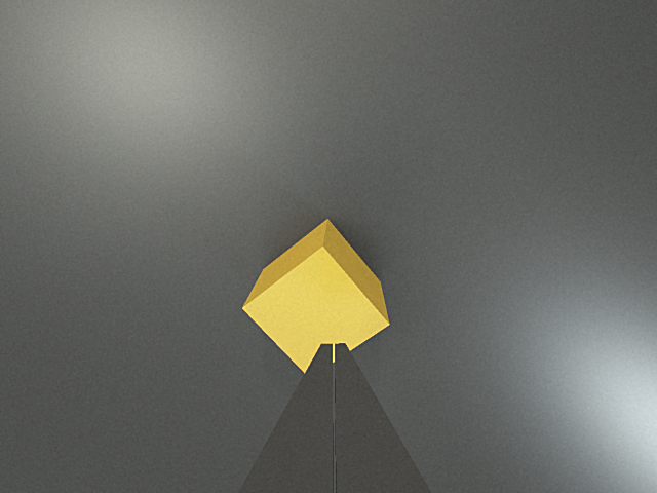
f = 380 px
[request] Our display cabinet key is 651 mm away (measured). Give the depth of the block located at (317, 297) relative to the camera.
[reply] 148 mm
